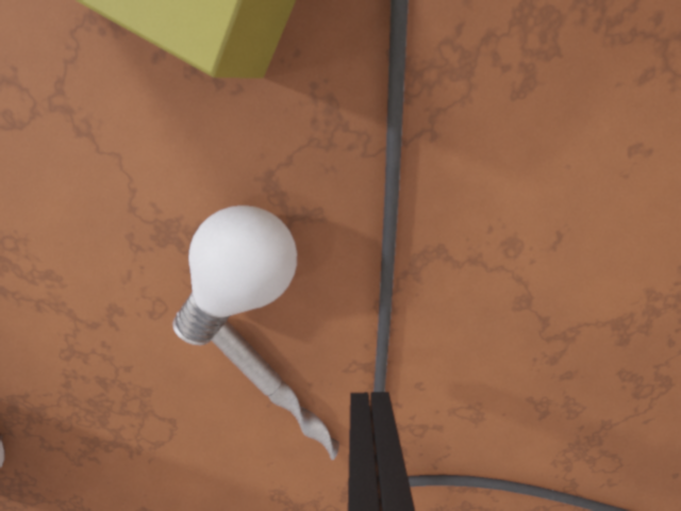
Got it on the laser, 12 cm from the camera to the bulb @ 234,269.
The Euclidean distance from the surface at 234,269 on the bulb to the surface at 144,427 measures 13.4 cm.
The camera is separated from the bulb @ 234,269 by 12 cm.
